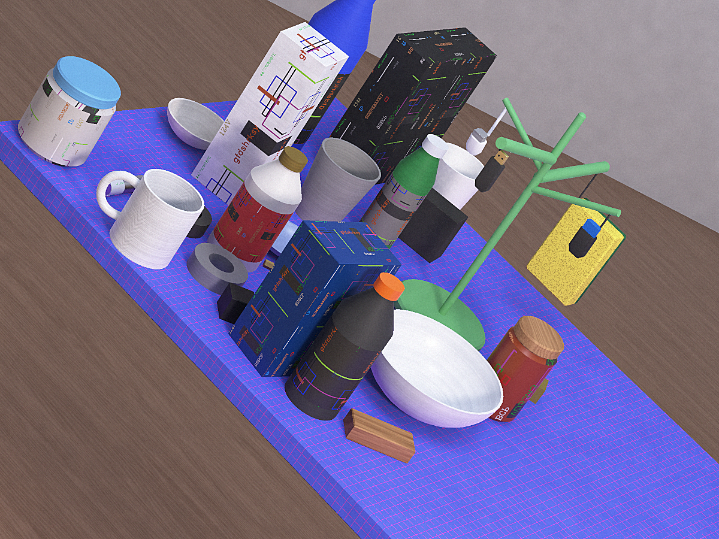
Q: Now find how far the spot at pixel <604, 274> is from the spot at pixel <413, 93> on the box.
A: Around 2.66 m, point to point.
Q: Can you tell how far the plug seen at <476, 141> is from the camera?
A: About 2.71 m from the camera.
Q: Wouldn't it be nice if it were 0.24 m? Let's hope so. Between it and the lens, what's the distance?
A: Maybe 2.71 m.
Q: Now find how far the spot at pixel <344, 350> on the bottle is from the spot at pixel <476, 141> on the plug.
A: Straight line: 0.41 m.
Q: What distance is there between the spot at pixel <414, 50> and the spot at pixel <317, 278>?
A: Straight line: 0.53 m.
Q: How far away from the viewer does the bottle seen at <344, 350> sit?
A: Maybe 2.41 m.
